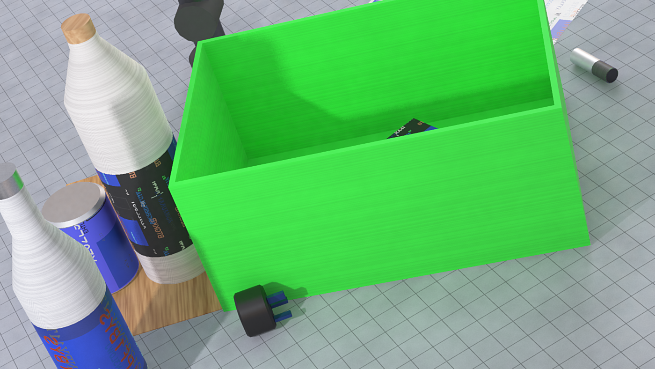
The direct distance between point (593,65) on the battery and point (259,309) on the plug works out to 0.49 m.
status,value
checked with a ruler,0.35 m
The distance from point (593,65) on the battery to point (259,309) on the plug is 0.35 m.
